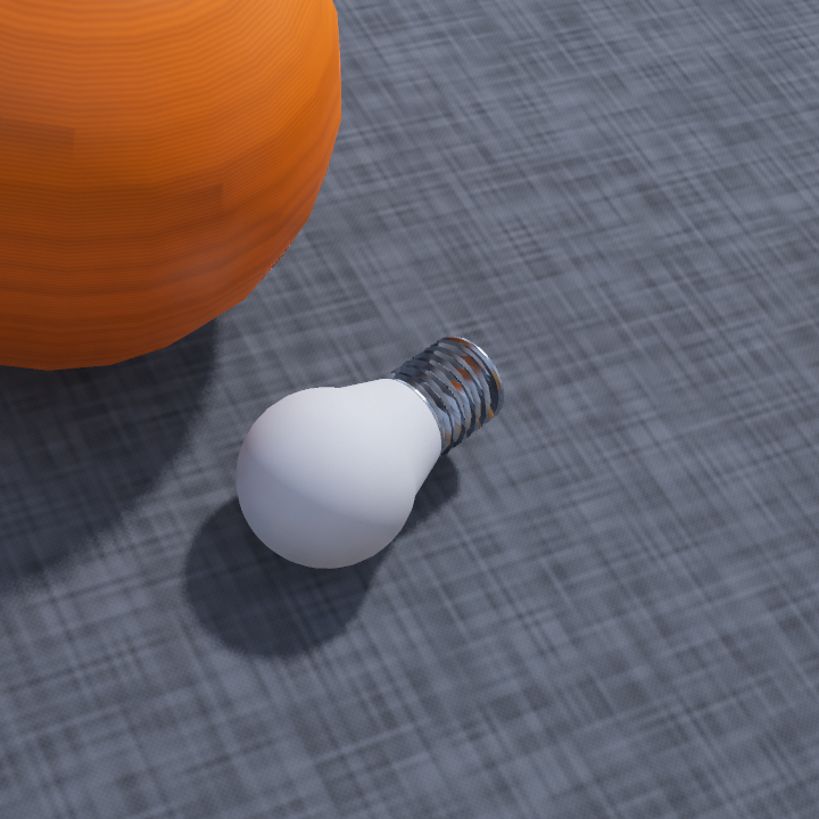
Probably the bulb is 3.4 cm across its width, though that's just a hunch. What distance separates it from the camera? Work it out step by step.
True size ≈ 2.0 cm
Edges: (305, 390), (420, 486)
Size in the image = sqrt((420 - 305)^2 + (486 - 390)^2) = 150 px
Focal length ≈ 1830 px
Distance = focal length * true size / size in the image = 1830 * 2.0 / 150 = 24.4 cm
